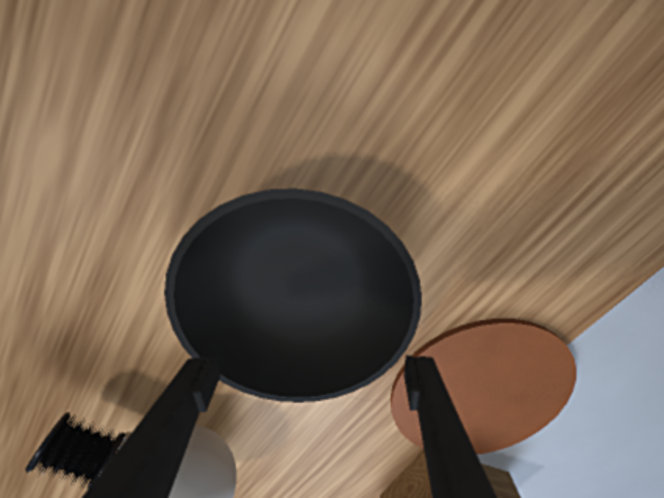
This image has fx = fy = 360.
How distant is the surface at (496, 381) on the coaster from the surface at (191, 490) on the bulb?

I'd say 149 millimetres.

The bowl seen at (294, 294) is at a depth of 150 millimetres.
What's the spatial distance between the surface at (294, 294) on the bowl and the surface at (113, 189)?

74 millimetres

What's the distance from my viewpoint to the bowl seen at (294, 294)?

150 millimetres.

